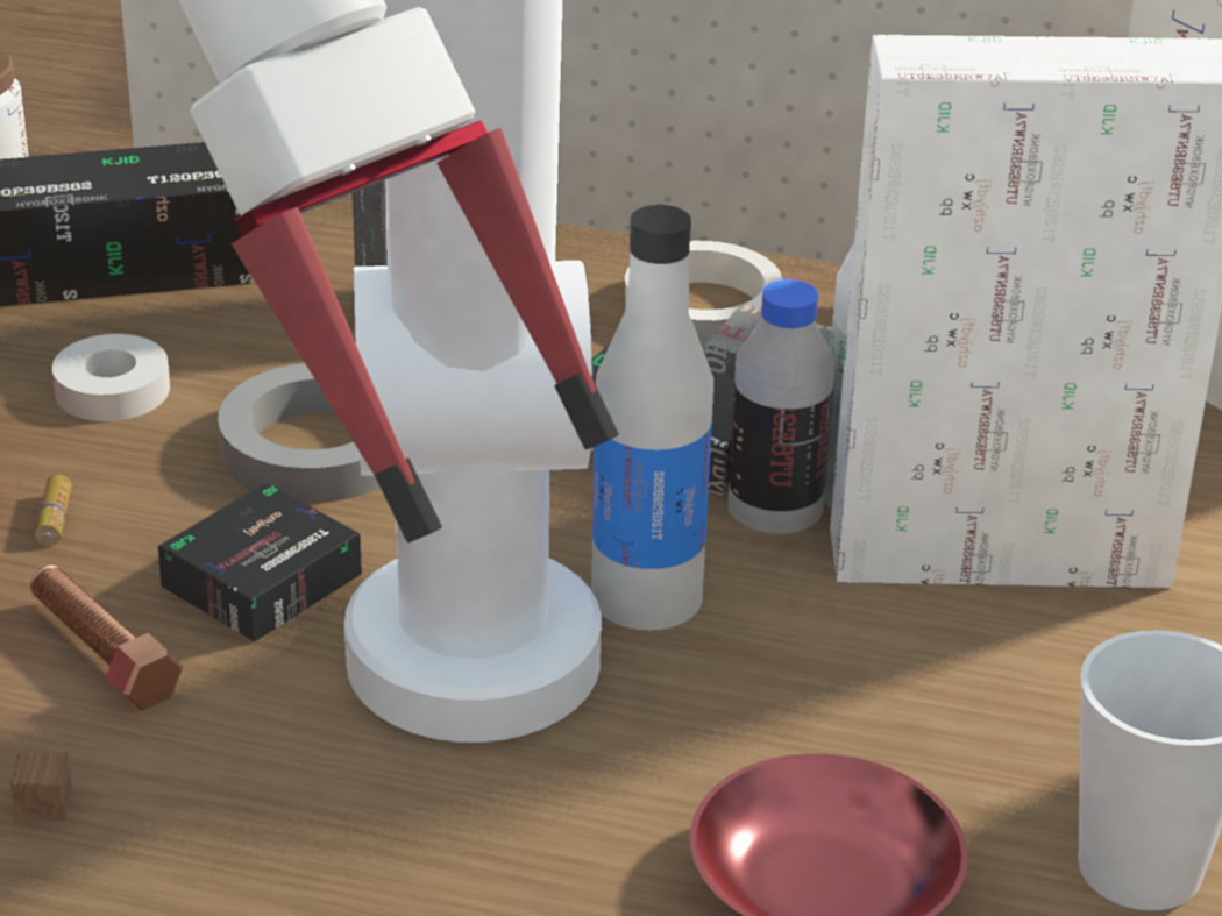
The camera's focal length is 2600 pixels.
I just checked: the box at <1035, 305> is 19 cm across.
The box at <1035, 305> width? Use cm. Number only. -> 19
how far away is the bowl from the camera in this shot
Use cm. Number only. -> 126.3
